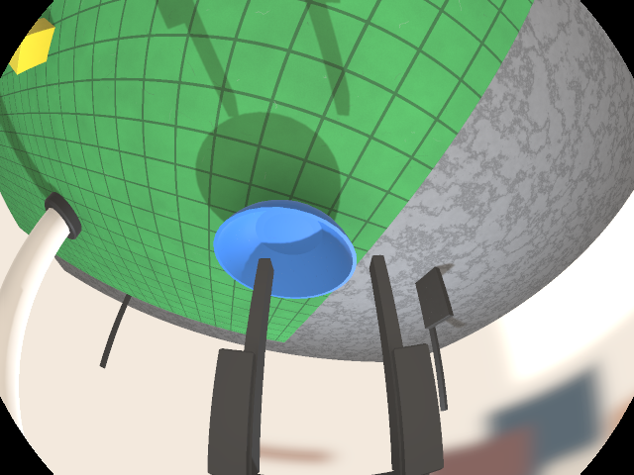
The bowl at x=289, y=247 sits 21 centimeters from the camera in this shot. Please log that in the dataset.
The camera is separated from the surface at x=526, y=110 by 68.6 centimeters.
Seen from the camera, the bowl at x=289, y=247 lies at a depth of 21 centimeters.
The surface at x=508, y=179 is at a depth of 103.4 centimeters.
